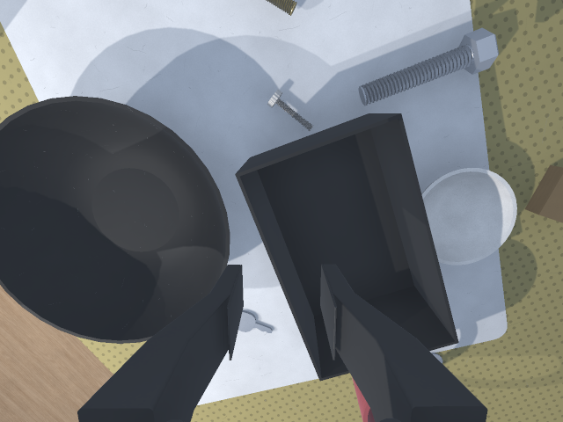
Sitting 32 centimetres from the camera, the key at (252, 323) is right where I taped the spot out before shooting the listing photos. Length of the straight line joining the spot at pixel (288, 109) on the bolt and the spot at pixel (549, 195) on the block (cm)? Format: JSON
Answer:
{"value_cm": 23}
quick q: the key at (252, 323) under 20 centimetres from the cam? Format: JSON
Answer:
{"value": false}
